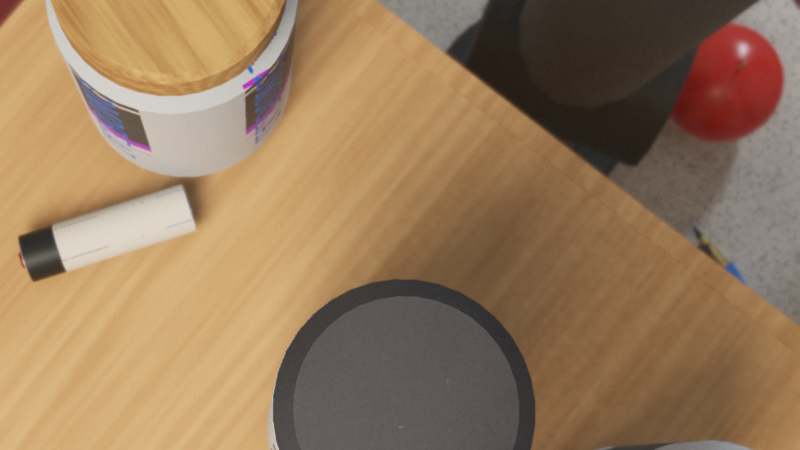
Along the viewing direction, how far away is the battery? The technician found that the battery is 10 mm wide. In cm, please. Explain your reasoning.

Real size ≈ 1.0 cm (given)
Edges: (97, 210), (112, 257)
Size in the image = √((112 - 97)² + (257 - 210)²) = 49 px
Focal length ≈ 1430 px
Depth = focal length · real size / size in the image = 1430 · 1.0 / 49 = 29.2 cm
